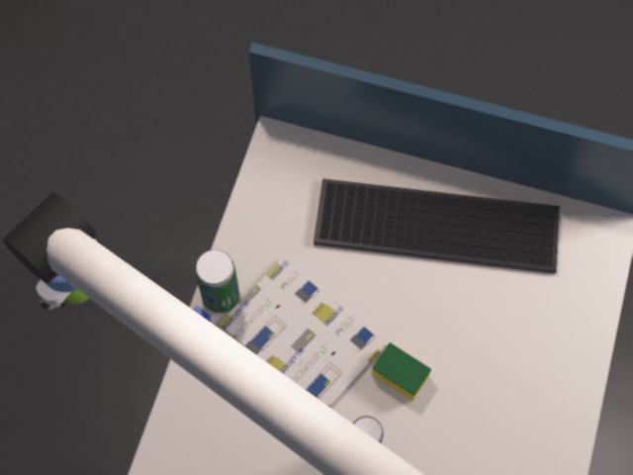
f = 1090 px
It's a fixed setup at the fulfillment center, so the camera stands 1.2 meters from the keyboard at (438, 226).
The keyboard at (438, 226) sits 1.2 meters from the camera.
